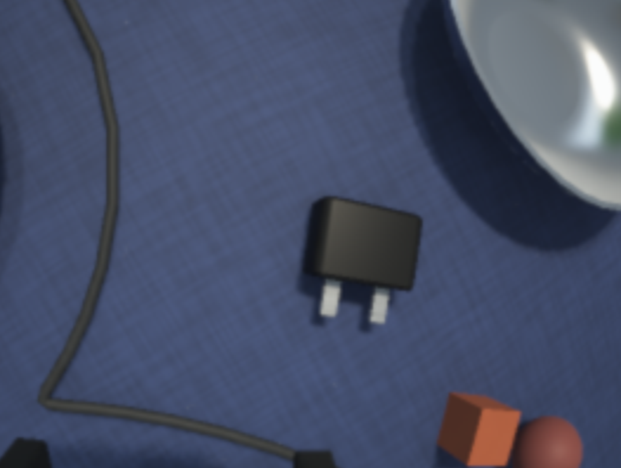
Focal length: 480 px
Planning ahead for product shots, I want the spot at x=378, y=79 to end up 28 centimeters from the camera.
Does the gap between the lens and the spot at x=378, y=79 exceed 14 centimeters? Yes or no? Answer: Yes.
